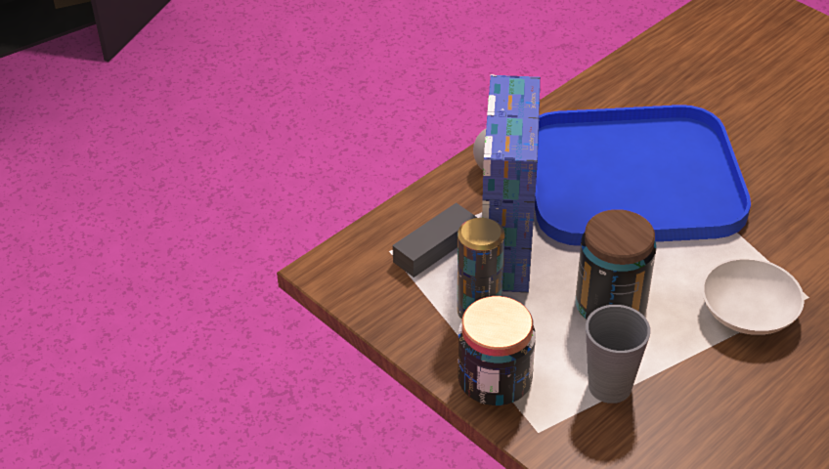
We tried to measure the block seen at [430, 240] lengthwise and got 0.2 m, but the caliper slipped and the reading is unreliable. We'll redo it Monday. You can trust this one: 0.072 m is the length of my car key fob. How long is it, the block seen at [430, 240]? Around 0.1 m.
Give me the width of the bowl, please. Around 0.1 m.
